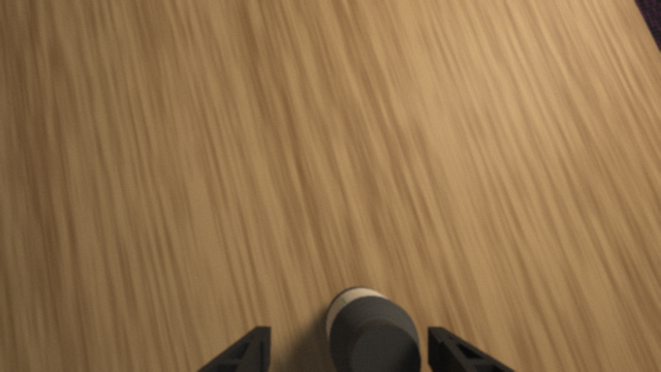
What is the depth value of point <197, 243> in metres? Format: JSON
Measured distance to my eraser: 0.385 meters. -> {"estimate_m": 0.245}
